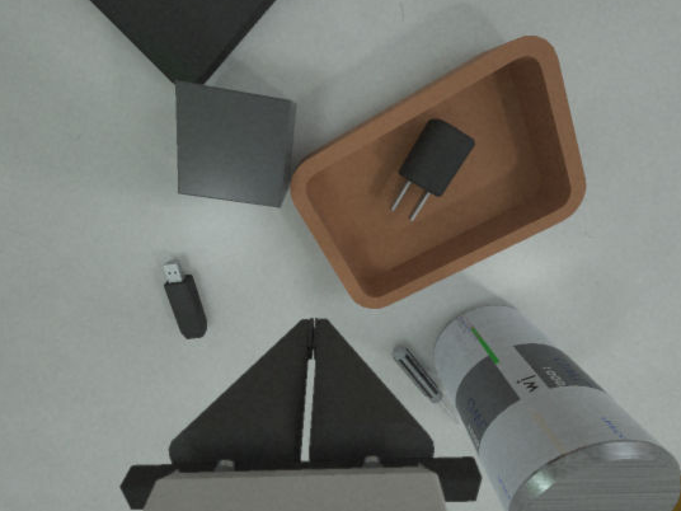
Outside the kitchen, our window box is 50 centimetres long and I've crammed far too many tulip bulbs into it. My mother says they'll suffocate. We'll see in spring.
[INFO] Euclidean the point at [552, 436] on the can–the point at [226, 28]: 23 centimetres
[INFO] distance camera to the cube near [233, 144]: 14 centimetres
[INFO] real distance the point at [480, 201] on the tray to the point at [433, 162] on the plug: 5 centimetres
